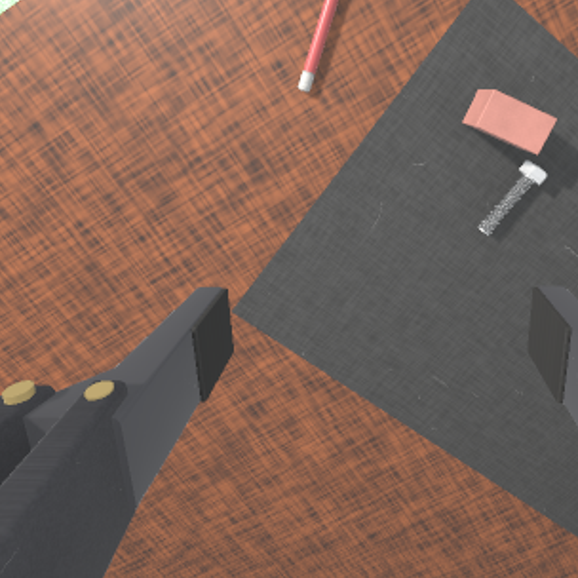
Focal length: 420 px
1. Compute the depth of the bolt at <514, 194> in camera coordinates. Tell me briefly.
The bolt at <514, 194> sits about 0.284 metres away.
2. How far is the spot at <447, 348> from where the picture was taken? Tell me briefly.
Maybe 0.369 metres.
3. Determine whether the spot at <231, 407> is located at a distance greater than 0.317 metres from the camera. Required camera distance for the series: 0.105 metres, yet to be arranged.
yes
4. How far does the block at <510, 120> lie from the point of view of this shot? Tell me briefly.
Estimated at 0.237 metres.
